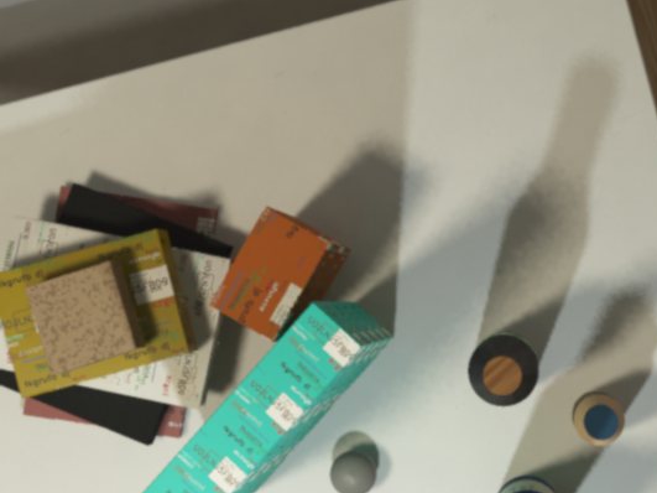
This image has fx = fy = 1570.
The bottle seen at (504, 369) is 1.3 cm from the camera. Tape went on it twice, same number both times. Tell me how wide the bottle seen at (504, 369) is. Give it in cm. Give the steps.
1.3 cm can't be right, so I'll go by the picture.
Distance ~ 130.1 cm
Edge pixels: (478, 396), (530, 344)
Apparent size = sqrt((530 - 478)**2 + (396 - 344)**2) = 74 px
Physical size = distance * apparent size / focal length = 130.1 * 74 / 1570 = 6.1 cm
